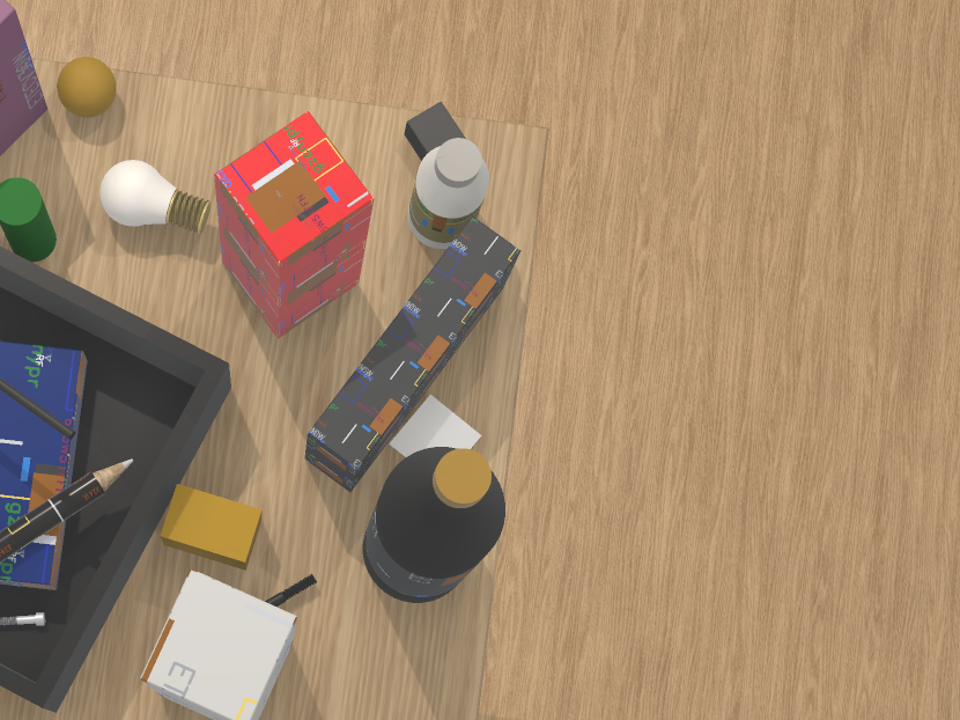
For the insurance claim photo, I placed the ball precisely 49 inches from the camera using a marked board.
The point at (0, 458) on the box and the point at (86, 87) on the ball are 10.7 inches apart.
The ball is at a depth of 49 inches.
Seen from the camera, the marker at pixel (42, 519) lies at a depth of 46.7 inches.
